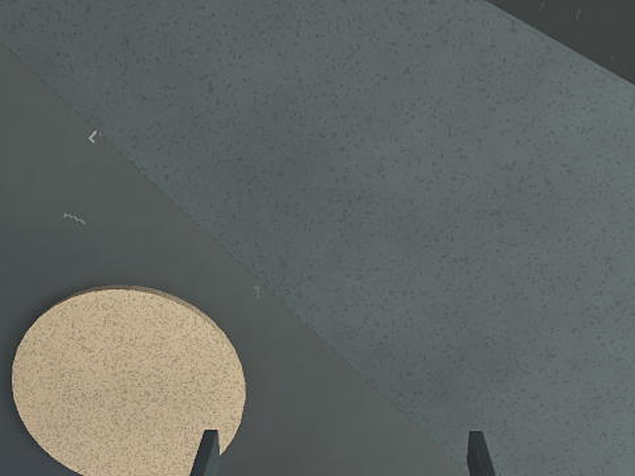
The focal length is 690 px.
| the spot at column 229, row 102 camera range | 23 cm. |
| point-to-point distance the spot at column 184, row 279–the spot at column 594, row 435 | 17 cm. |
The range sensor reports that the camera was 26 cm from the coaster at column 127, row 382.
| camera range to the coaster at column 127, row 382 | 26 cm. |
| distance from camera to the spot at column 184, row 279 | 25 cm. |
